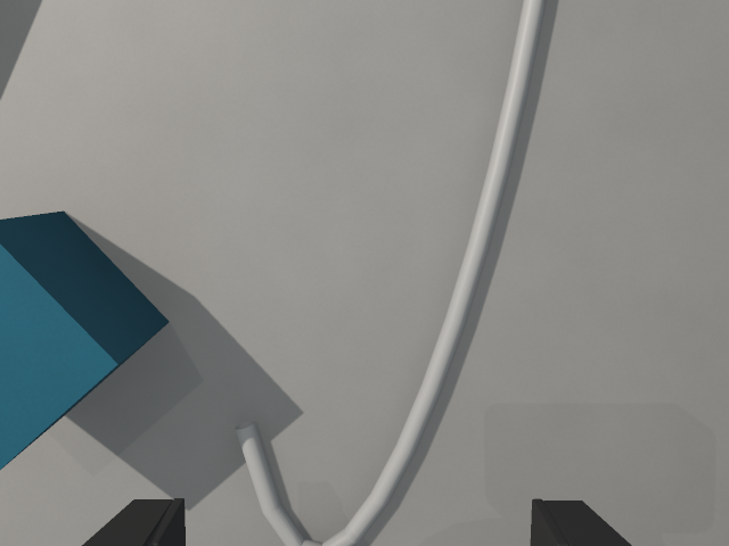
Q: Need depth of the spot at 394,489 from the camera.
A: 0.22 meters.
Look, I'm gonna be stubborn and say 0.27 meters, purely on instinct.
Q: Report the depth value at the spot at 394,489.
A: 0.22 meters.
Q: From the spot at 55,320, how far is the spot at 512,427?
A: 0.142 meters.
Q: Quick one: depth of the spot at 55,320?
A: 0.161 meters.
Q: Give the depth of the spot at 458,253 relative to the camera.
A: 0.208 meters.
